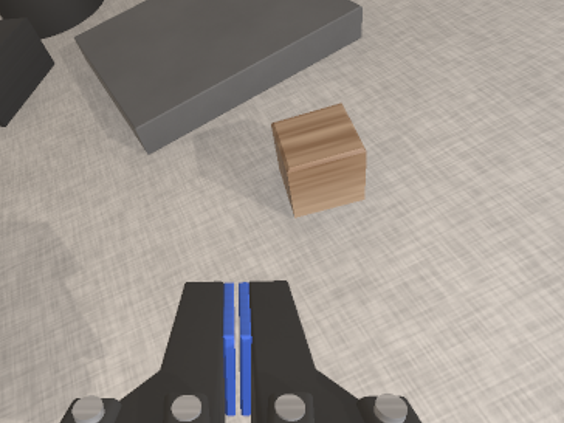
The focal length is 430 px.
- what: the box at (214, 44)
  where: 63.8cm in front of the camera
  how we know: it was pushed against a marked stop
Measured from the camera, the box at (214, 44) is 63.8cm away.
